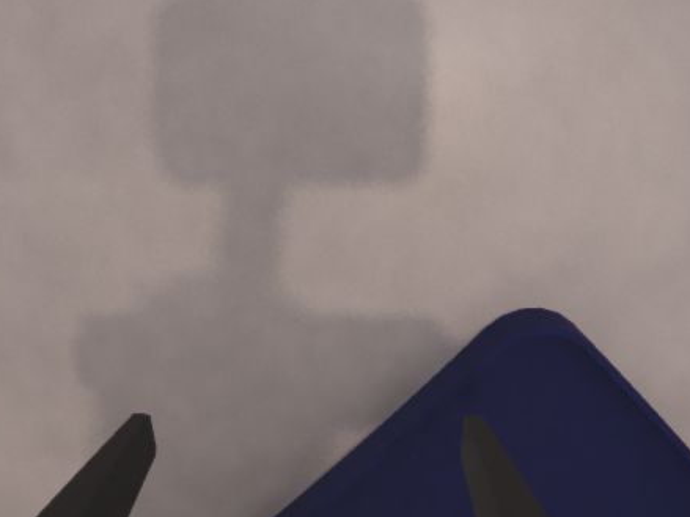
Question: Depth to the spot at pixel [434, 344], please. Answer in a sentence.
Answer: Its depth is about 0.15 m.

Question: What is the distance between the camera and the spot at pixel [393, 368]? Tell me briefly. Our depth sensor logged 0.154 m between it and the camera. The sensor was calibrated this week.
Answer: Using the given value, 0.154 m.

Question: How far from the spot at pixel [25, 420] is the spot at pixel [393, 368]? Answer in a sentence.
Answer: It comes to 0.118 m.

